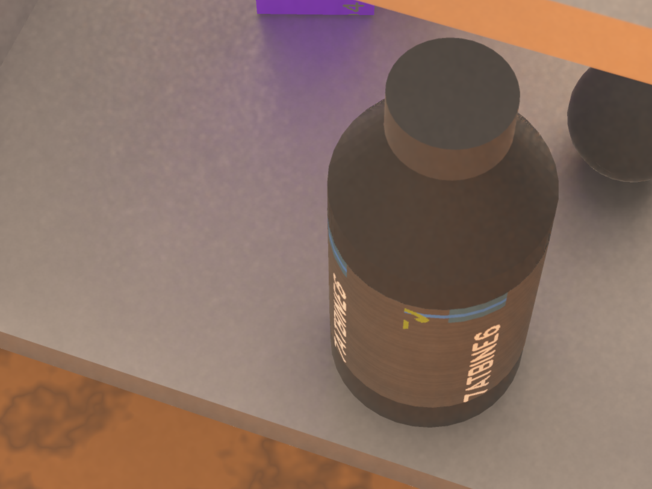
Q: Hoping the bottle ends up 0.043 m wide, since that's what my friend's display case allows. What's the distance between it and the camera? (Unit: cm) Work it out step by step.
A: True size ~ 5.5 cm
Edge pixels: (327, 233), (551, 231)
Size in pixels = sqrt((551 - 327)**2 + (233 - 231)**2) = 224 px
Focal length ~ 1550 px
Distance = focal length * true size / size in pixels = 1550 * 5.5 / 224 = 38.1 cm
